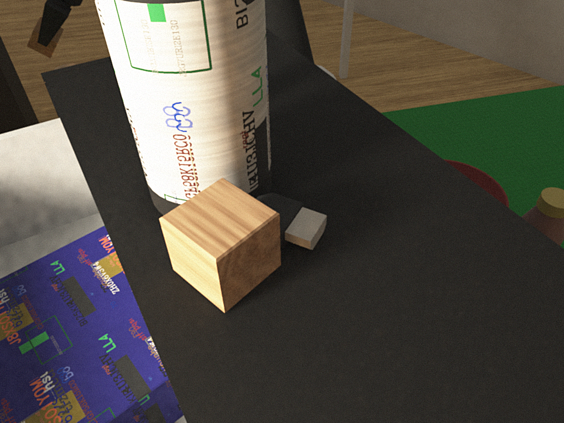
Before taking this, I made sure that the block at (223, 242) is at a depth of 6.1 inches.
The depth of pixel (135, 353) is 9.2 inches.
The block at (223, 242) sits 6.1 inches from the camera.
